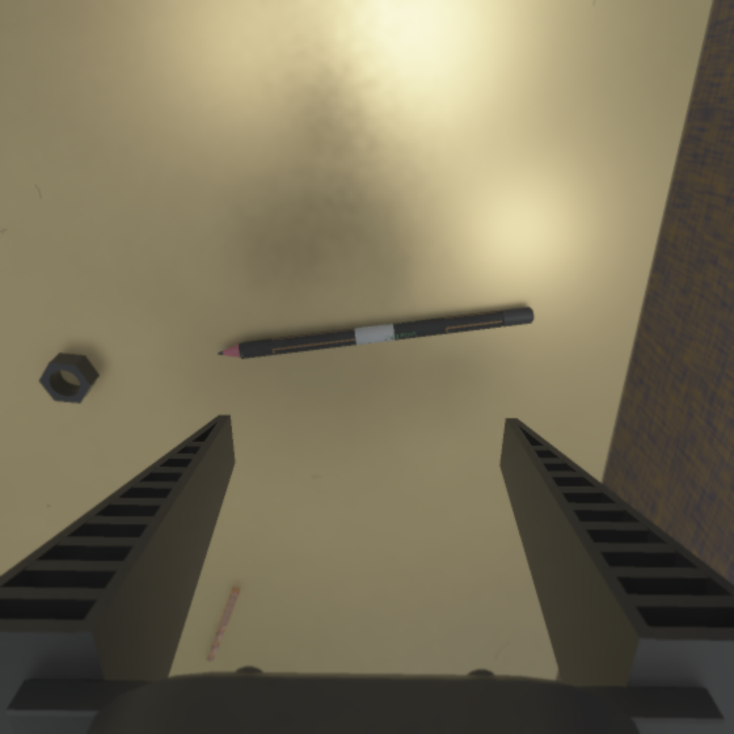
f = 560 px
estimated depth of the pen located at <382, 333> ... 24.2 cm
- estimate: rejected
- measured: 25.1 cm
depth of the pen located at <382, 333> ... 25.1 cm
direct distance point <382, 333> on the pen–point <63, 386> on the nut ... 15.1 cm
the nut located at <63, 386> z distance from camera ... 26.3 cm
